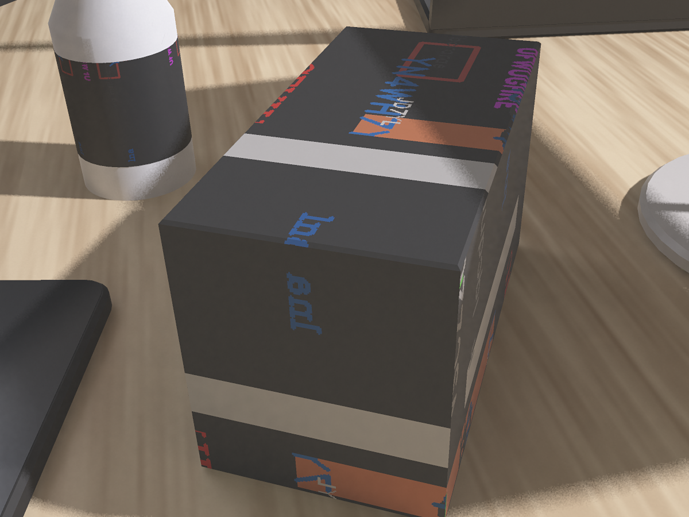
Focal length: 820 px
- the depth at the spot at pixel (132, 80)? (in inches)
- 11.9 inches
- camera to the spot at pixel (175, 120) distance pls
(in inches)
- 12.7 inches
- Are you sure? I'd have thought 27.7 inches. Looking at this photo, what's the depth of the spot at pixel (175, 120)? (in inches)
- 12.7 inches
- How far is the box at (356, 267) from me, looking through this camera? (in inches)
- 6.3 inches
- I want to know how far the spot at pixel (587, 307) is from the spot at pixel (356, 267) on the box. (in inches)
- 5 inches
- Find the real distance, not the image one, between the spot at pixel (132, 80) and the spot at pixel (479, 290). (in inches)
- 6.8 inches
